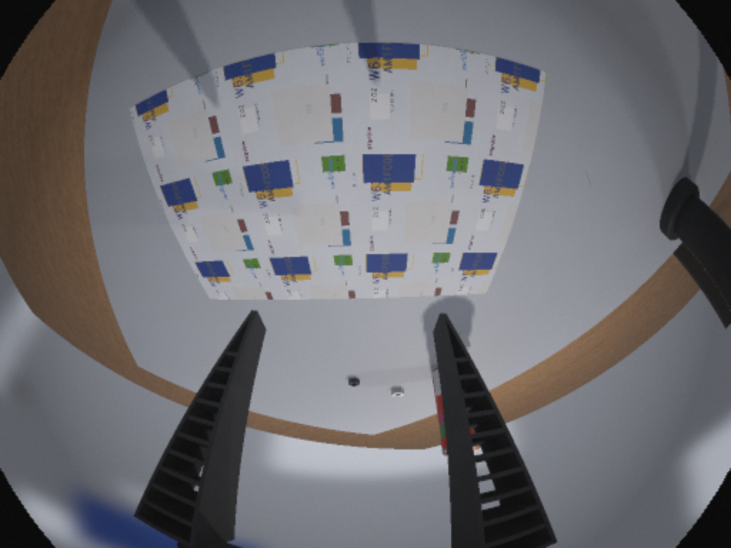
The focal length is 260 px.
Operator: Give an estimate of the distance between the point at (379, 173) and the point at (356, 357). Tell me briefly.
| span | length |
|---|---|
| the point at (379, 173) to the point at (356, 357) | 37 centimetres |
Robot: From the point at (379, 173) to the point at (356, 357) it is 37 centimetres.
